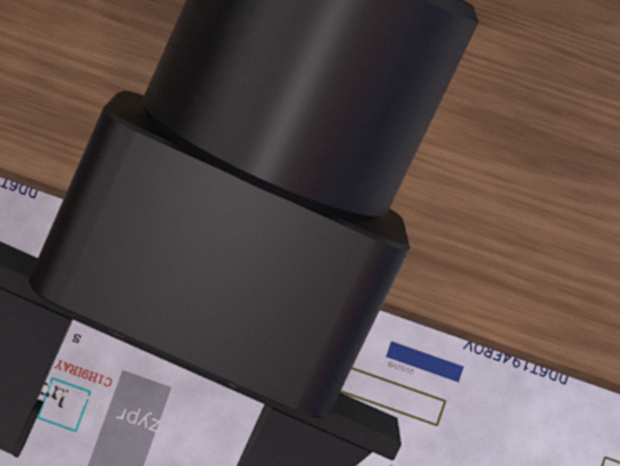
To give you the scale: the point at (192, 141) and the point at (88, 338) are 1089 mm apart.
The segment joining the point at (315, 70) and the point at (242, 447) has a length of 1093 mm.
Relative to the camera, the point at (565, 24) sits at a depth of 765 mm.
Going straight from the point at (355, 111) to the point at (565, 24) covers 424 mm.
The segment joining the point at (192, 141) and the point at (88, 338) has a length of 1089 mm.
